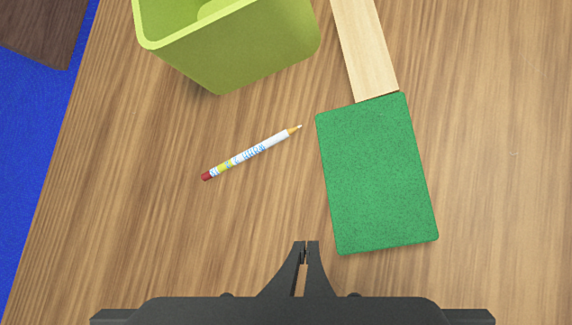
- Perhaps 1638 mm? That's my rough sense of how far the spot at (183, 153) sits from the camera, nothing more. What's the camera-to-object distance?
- 346 mm
